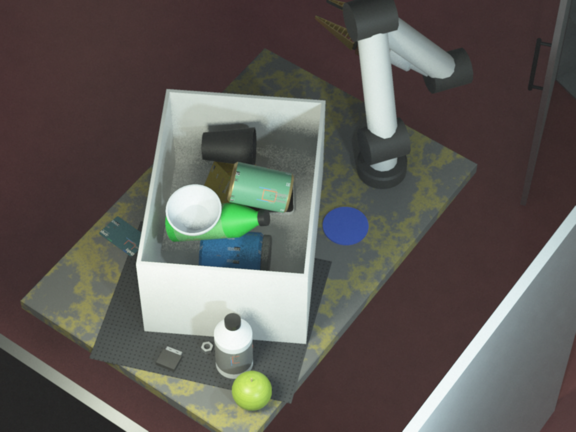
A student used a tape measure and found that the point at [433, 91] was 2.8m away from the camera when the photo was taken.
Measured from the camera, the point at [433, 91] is 2.8m away.
